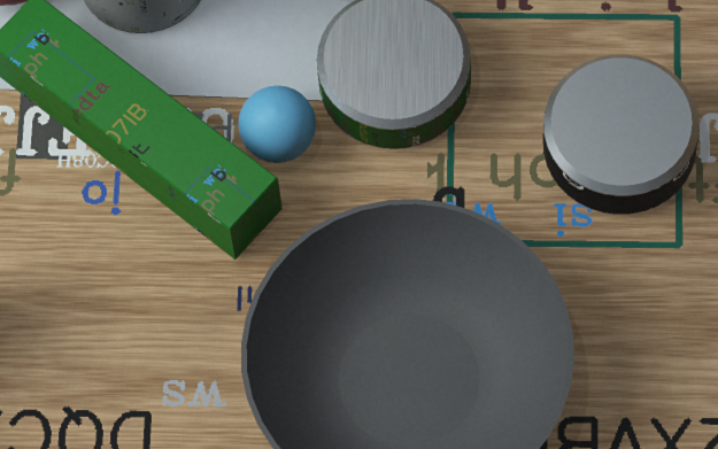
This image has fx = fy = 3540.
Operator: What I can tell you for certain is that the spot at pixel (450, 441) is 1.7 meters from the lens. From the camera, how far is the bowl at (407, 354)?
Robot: 1.72 meters.
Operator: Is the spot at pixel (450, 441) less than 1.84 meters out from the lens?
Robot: Yes.
